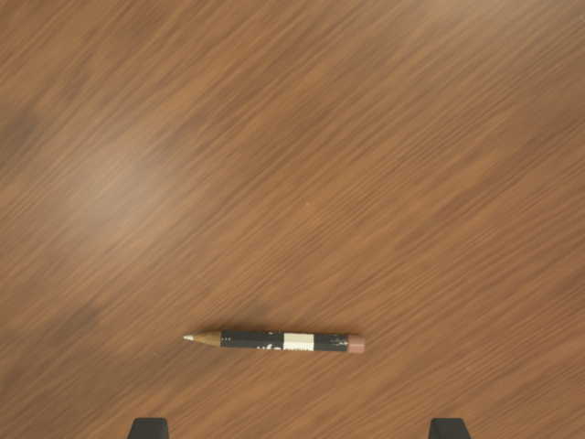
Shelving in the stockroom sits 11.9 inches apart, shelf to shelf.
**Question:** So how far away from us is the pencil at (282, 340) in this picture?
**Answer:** 10.2 inches

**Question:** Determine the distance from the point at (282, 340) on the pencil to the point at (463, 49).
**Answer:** 6.5 inches

